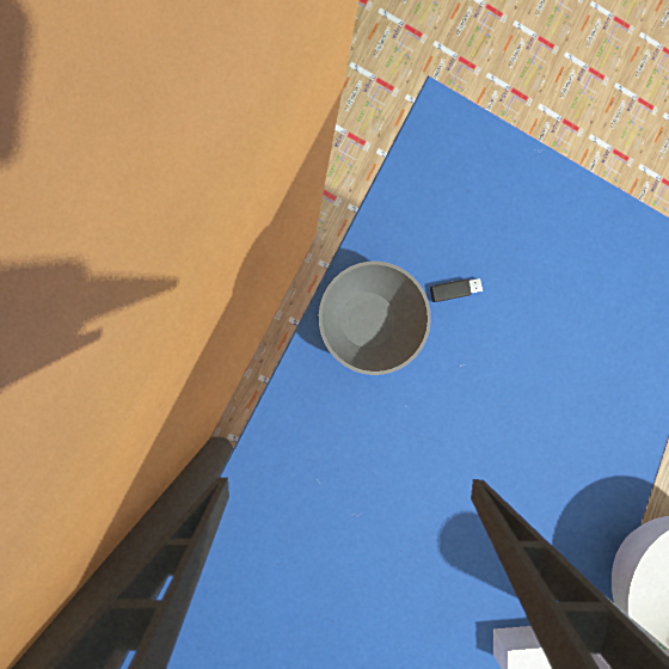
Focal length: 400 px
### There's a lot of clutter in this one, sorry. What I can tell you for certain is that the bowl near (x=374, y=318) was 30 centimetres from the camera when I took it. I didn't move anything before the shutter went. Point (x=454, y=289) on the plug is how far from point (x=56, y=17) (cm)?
26.7cm

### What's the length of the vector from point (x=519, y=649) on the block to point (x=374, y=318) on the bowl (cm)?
26cm

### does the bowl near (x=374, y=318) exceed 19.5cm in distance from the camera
yep

